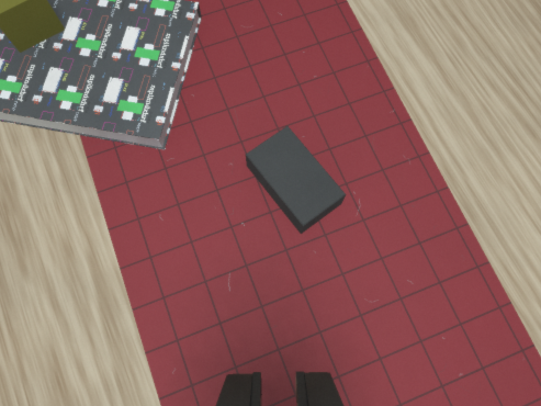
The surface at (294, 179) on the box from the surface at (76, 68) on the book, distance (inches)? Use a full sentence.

A straight line from the surface at (294, 179) on the box to the surface at (76, 68) on the book would be 8 in long.

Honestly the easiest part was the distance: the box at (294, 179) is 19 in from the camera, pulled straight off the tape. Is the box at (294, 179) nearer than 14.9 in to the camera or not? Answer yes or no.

no

